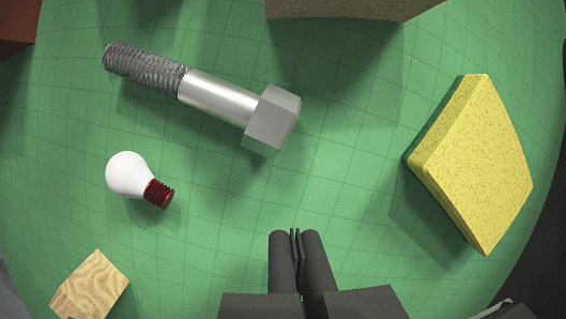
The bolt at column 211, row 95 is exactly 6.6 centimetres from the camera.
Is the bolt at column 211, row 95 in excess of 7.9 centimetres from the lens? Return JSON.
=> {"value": false}
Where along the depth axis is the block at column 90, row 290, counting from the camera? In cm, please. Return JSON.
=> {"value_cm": 7.3}
